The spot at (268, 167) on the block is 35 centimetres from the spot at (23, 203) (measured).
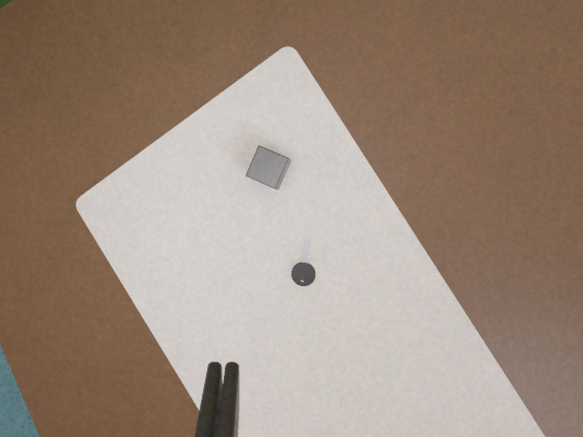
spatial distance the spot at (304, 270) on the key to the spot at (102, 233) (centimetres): 27
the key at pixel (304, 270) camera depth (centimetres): 41
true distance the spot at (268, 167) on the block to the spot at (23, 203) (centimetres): 35
